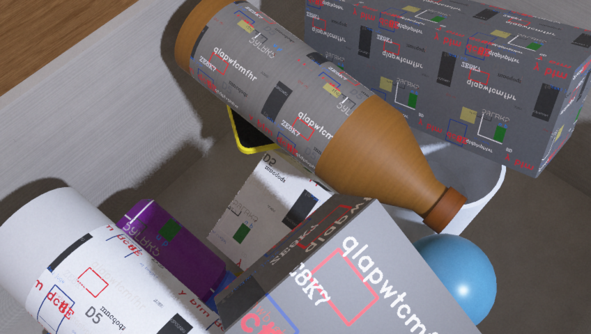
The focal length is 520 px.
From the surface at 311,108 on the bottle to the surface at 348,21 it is 8.5 cm.
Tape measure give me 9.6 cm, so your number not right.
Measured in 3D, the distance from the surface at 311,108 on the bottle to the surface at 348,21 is 9.6 cm.
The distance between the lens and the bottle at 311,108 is 37.4 cm.
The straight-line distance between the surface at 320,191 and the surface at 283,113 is 12.2 cm.
